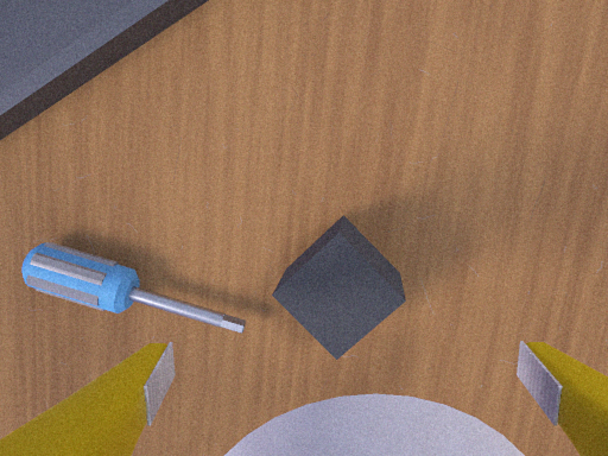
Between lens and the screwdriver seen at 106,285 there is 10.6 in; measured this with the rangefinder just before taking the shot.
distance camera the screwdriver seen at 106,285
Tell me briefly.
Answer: 10.6 in.
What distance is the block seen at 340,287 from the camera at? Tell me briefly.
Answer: That's 9.2 in.
